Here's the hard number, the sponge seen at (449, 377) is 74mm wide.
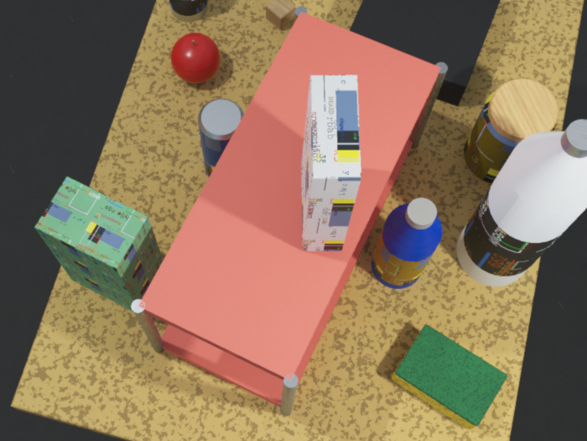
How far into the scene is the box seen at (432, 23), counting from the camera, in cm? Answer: That's 108.8cm.
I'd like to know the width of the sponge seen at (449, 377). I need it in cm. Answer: Based on your figure, 7.4cm.
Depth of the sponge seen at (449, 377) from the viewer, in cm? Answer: Depth: 95.1cm.
